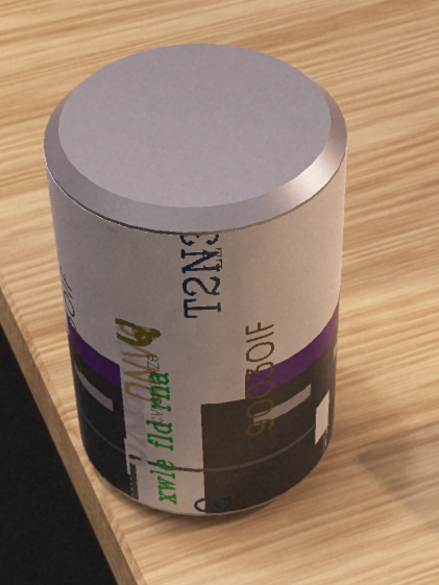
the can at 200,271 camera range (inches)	13.9
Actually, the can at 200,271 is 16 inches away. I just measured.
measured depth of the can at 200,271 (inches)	16
